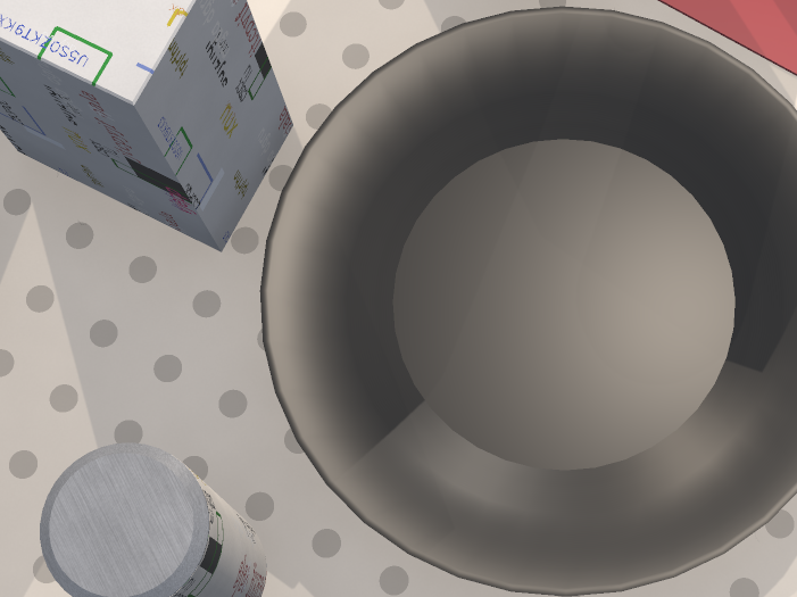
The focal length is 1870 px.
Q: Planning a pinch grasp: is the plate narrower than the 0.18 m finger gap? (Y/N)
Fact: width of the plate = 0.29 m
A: N
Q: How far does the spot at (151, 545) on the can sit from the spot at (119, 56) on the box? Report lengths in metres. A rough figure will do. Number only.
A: 0.19
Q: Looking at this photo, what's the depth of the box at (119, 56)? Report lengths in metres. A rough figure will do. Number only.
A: 0.74
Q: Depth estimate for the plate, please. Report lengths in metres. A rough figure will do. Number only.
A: 0.92
